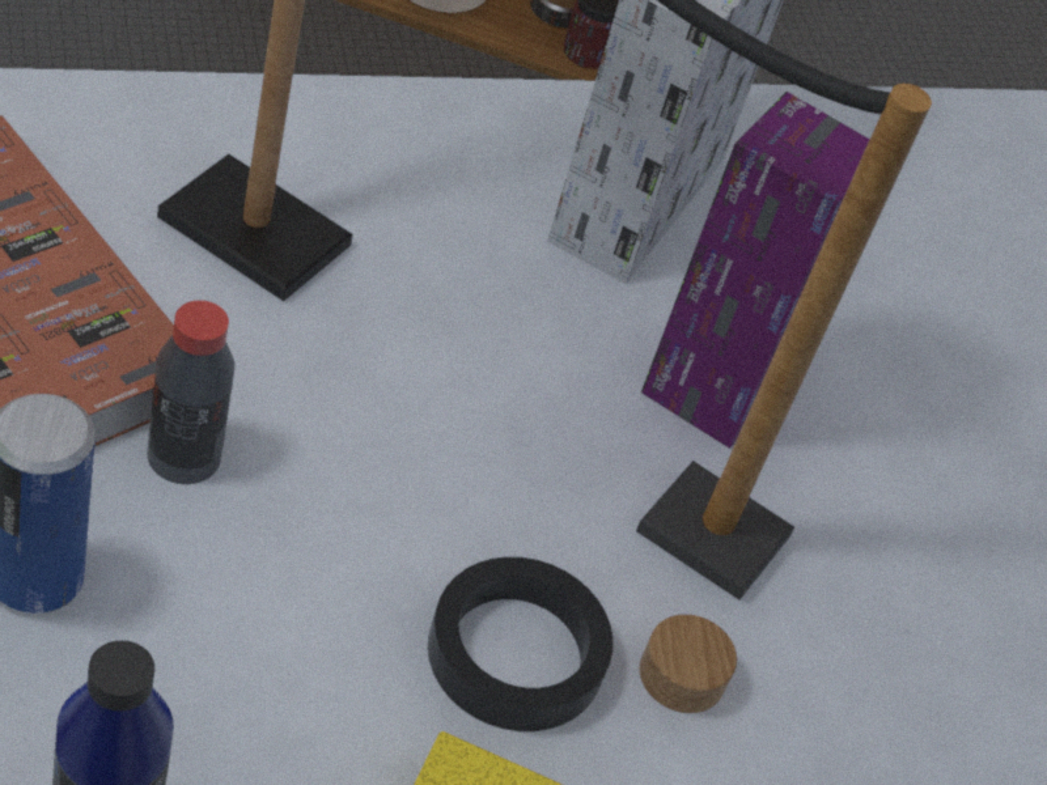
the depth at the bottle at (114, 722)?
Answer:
Around 94.7 cm.
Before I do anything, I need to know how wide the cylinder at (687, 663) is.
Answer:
Just about 5 cm.
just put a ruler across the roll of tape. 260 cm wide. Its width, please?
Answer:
About 10.2 cm, going by the photo. Is 260 cm a typo?
